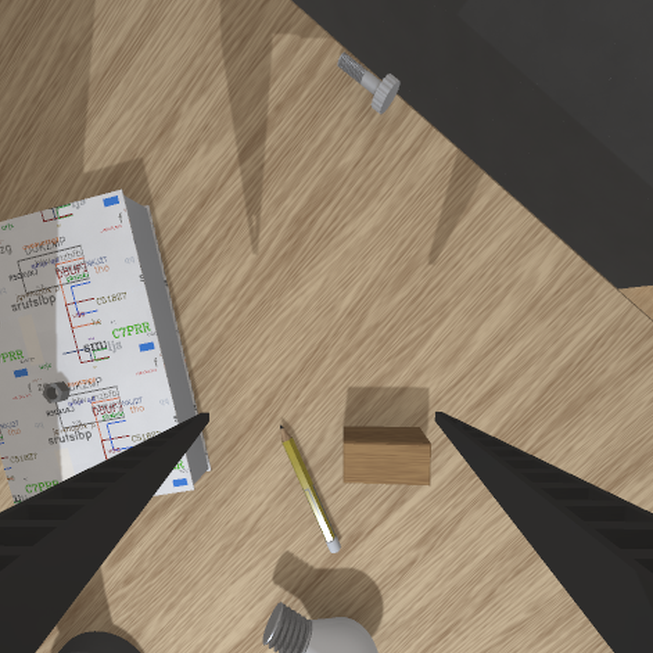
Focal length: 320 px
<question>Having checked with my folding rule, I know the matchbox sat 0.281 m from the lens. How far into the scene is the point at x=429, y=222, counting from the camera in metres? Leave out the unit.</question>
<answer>0.223</answer>
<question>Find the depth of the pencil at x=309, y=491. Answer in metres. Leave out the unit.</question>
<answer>0.222</answer>
